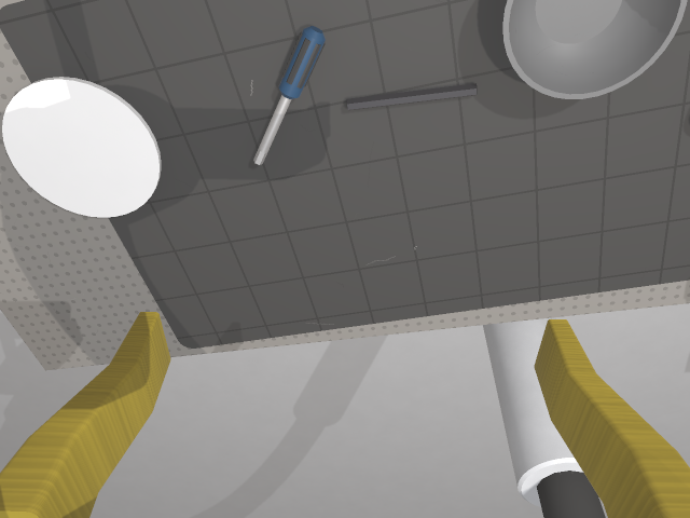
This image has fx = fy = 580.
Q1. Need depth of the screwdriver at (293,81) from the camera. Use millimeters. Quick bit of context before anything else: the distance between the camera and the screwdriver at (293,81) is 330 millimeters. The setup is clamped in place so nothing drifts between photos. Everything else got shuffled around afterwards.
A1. 330 millimeters from the camera.

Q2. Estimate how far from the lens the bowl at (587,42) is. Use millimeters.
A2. 320 millimeters.

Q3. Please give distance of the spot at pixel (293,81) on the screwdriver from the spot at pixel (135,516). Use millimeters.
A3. It comes to 2103 millimeters.

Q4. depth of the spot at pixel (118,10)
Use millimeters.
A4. The camera is 323 millimeters from the spot at pixel (118,10).

